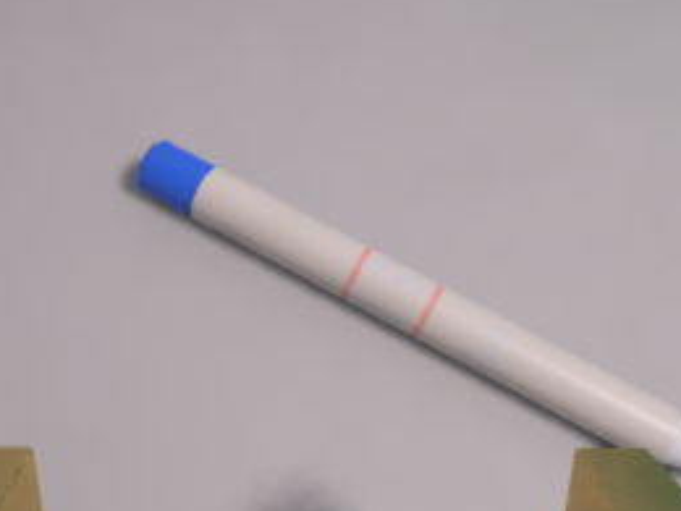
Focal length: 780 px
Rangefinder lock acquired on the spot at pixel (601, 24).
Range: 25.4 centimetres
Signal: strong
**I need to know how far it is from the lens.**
25.4 centimetres.

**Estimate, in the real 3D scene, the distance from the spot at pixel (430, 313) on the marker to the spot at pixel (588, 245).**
It comes to 5.8 centimetres.

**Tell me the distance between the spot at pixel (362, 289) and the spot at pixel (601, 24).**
Straight line: 14.7 centimetres.

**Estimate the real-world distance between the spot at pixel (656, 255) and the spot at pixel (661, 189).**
Straight line: 2.4 centimetres.

